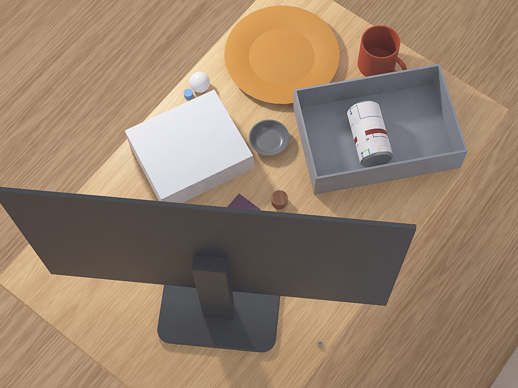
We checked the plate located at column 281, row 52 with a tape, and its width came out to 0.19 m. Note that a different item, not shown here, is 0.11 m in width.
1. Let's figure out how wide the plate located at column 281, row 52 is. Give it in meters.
0.19
